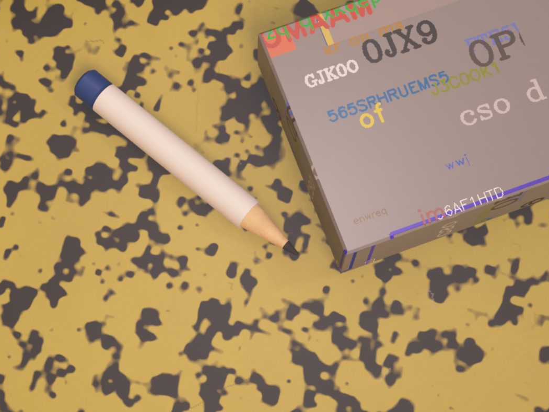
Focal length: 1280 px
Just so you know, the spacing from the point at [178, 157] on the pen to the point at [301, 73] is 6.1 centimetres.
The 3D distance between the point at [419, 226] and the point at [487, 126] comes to 5 centimetres.
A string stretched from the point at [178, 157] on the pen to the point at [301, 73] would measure 6.1 centimetres.
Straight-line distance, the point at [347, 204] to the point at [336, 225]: 0.9 centimetres.
